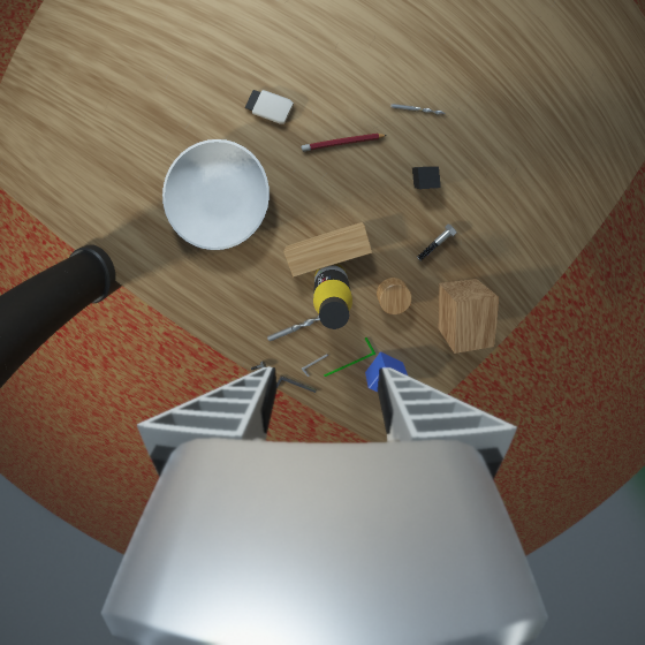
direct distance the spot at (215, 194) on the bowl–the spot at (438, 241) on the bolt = 29 cm
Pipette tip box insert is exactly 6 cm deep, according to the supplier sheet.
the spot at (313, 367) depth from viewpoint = 49 cm
